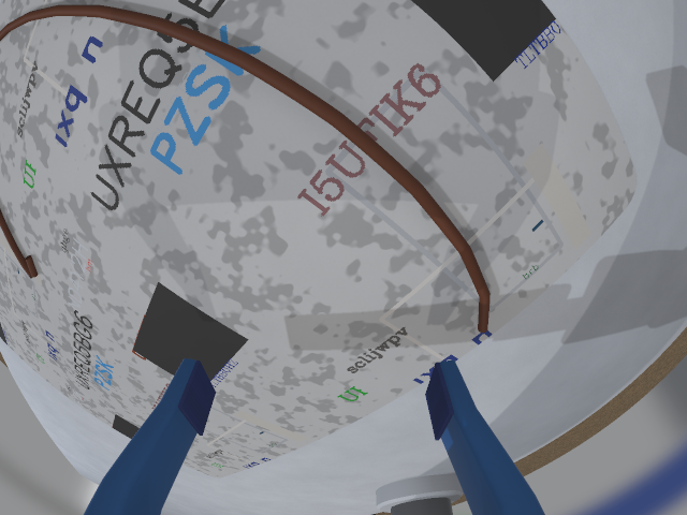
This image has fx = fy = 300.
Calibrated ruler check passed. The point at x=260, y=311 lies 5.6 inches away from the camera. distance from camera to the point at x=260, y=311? 5.6 inches.
